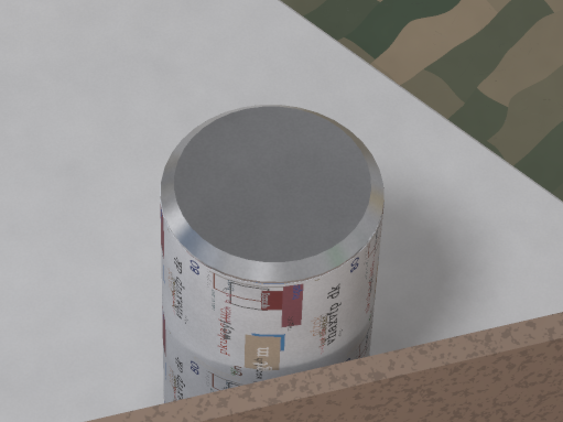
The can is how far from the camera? Close to 75.1 cm.
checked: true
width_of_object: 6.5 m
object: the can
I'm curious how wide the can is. About 6.5 cm, going by the photo. Is 6.5 m a typo?
